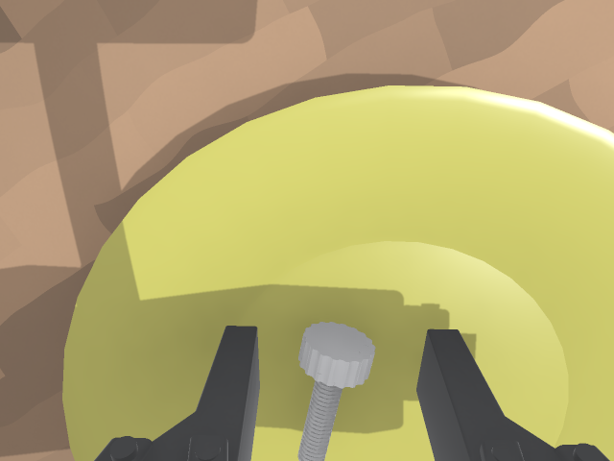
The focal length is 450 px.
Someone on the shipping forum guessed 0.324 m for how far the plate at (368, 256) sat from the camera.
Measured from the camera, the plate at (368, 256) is 0.122 m away.
